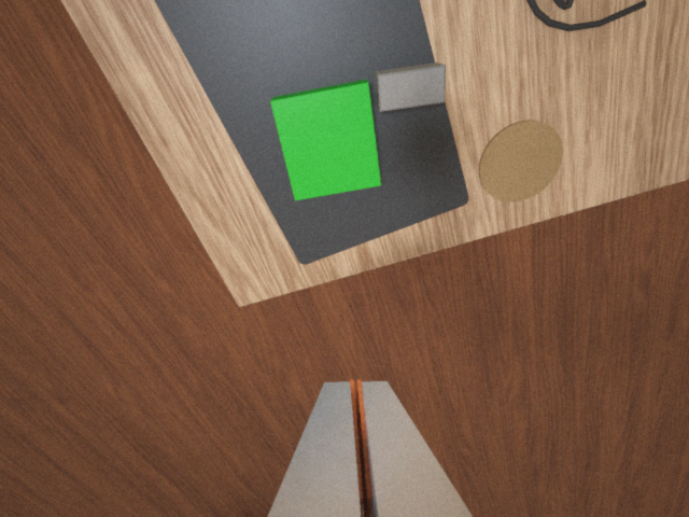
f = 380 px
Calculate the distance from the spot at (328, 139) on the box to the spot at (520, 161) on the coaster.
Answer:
8.3 in
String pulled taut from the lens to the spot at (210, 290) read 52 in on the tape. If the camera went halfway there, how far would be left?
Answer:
26 in
